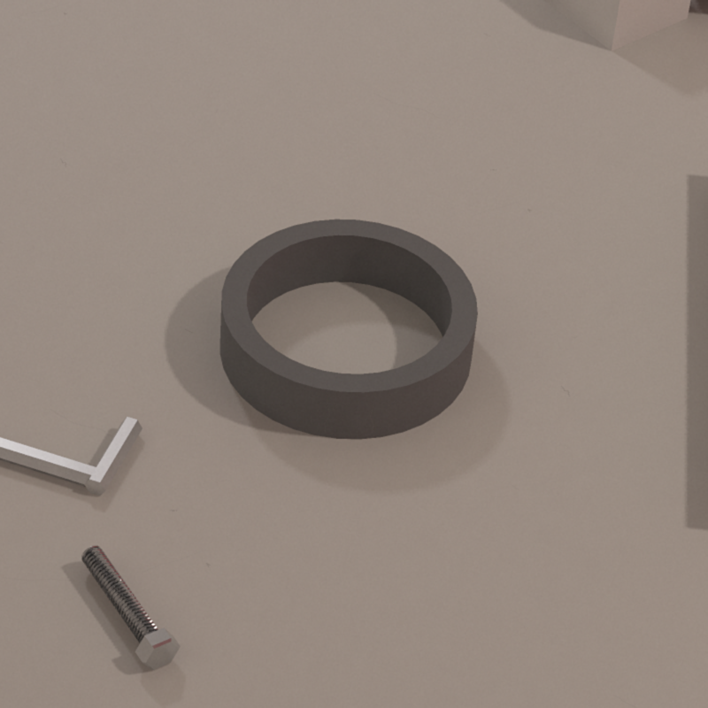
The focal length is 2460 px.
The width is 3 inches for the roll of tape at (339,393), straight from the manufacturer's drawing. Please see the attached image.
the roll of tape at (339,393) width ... 3 inches
